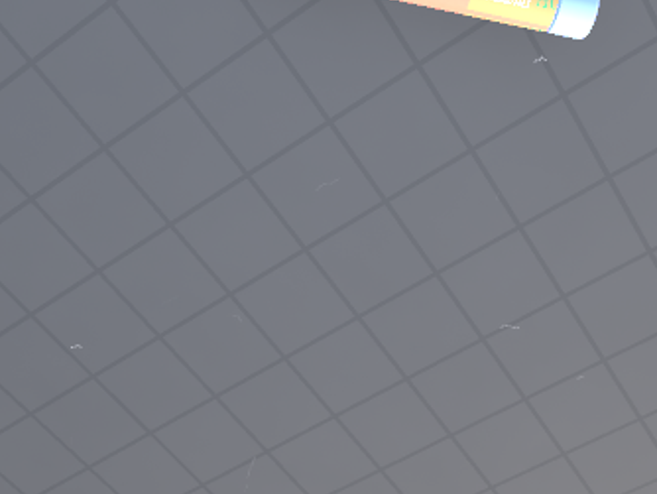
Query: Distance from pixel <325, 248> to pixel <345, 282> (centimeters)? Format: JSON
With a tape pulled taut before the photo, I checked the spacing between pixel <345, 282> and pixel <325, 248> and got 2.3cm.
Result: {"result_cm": 2.3}
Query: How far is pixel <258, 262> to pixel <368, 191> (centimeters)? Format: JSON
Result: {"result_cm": 7.3}
